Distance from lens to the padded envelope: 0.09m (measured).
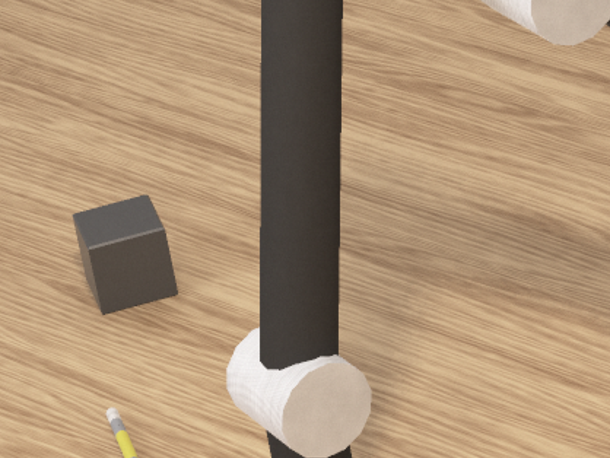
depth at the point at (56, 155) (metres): 3.15
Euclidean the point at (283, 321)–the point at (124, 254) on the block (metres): 0.41
